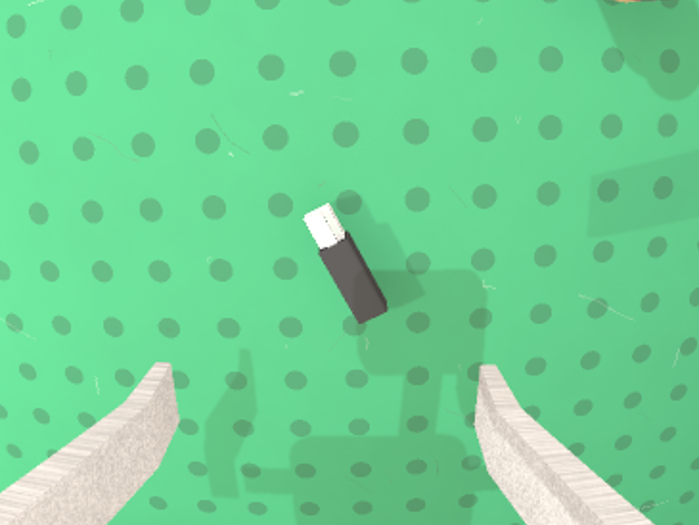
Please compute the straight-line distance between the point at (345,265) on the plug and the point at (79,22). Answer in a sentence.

It's about 6.2 inches.

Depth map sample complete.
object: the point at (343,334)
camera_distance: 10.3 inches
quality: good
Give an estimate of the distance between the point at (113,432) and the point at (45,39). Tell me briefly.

6.8 inches

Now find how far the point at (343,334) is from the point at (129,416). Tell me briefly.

5.4 inches

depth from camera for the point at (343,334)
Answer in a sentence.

That's given as 10.3 inches.

